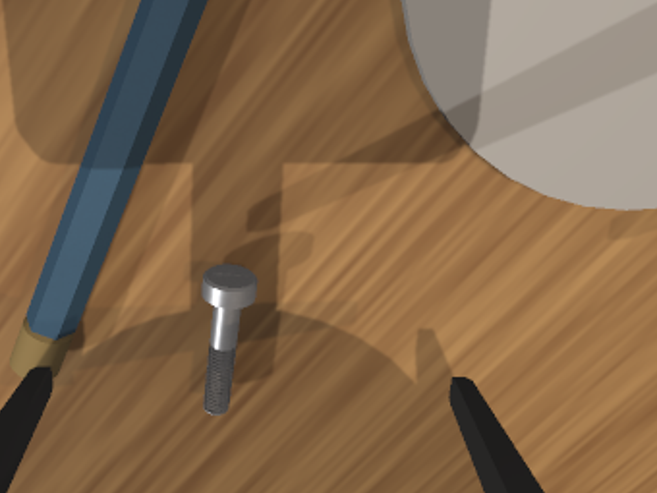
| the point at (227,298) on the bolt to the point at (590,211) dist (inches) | 3 |
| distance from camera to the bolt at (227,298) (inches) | 5 |
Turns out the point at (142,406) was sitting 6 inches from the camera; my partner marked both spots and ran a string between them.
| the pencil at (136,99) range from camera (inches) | 4 |
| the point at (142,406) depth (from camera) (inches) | 6 |
